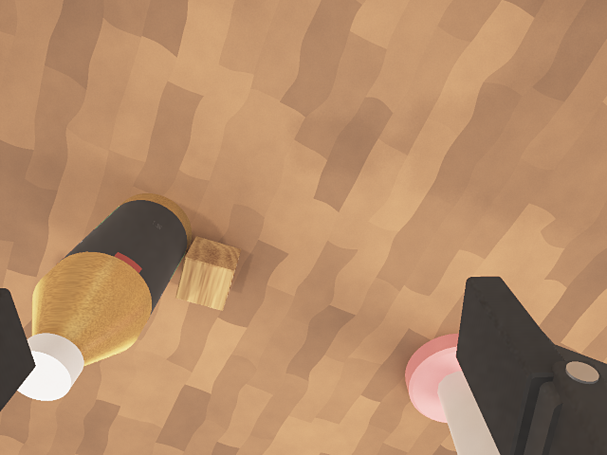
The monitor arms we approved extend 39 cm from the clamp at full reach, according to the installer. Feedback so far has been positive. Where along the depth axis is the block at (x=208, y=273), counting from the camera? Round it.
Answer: about 33 cm
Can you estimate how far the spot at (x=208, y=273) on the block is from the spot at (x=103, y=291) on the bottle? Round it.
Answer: about 10 cm
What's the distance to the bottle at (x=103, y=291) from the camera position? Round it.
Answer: about 24 cm
